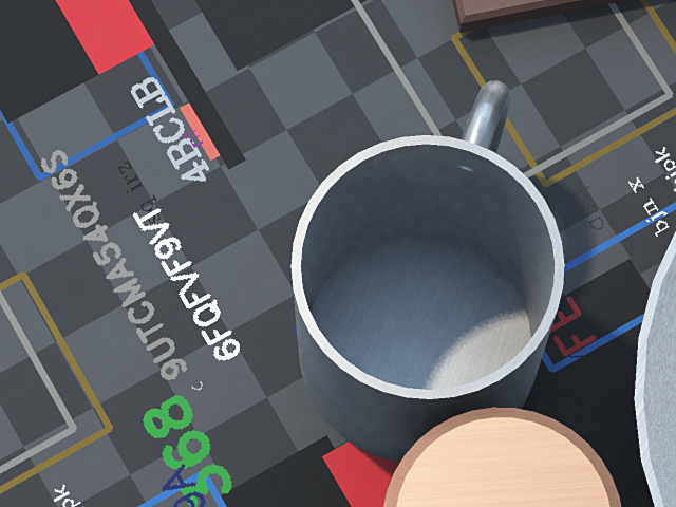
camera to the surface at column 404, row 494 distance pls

773 mm

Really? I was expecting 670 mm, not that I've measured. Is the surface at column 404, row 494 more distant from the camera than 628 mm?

yes

